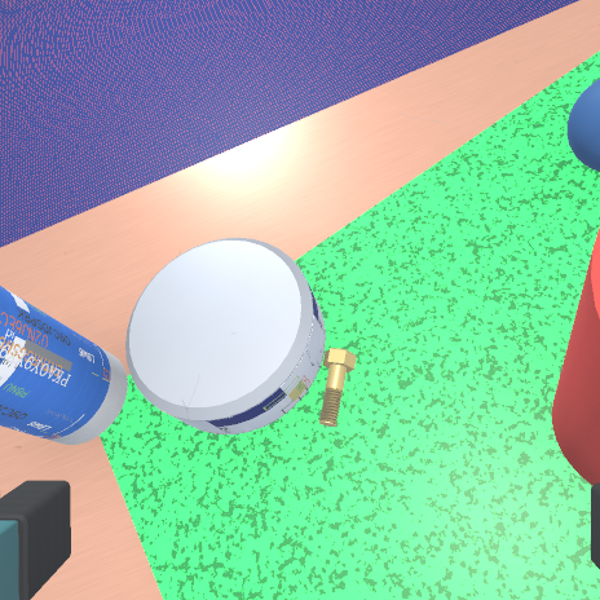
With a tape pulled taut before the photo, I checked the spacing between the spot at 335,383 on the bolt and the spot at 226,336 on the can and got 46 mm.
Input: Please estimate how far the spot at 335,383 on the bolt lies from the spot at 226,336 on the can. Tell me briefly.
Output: From what you told me, 46 mm.
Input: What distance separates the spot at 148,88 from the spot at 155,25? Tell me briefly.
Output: Straight line: 304 mm.
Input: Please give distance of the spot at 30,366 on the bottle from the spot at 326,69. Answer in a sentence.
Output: It comes to 1348 mm.
